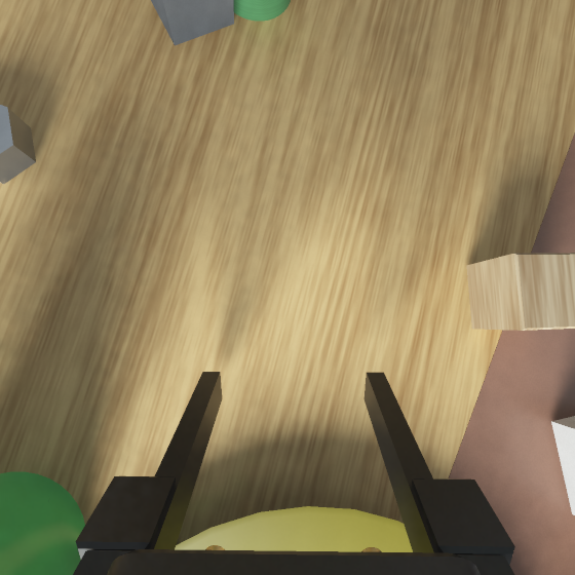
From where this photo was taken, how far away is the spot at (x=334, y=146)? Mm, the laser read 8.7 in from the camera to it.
8.7 in
